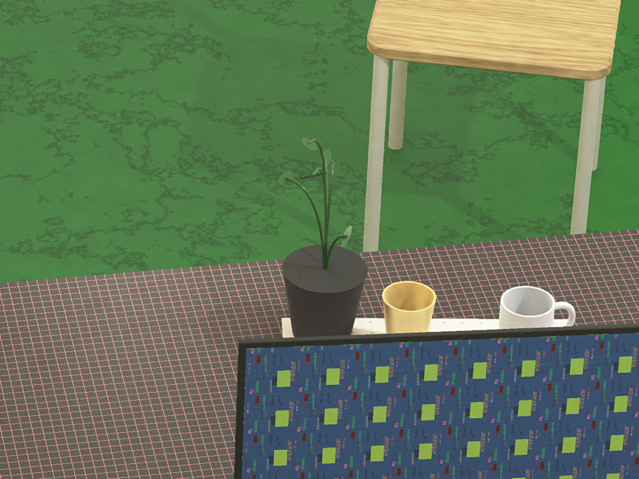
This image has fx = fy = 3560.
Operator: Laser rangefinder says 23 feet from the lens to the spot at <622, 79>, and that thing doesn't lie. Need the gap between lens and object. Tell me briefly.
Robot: 23 feet from the camera.
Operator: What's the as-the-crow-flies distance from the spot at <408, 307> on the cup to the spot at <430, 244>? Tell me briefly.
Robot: Straight line: 4.7 feet.
